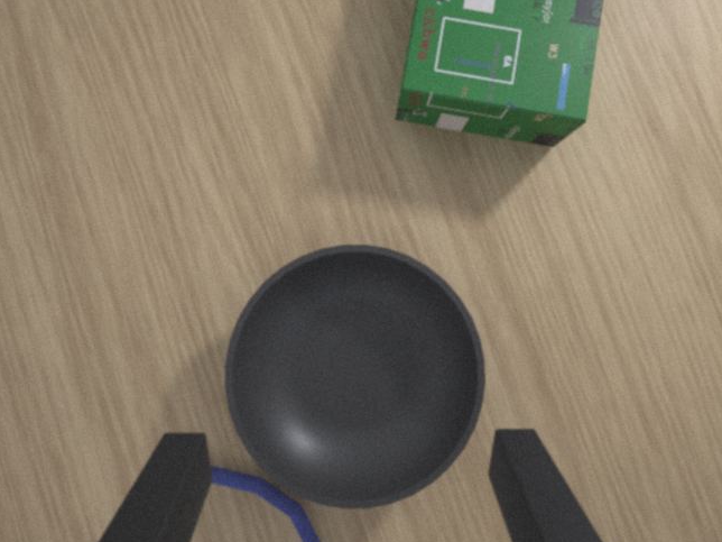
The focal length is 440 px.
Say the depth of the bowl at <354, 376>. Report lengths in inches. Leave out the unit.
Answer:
7.7
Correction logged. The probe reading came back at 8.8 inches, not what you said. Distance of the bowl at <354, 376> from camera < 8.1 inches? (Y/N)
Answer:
N
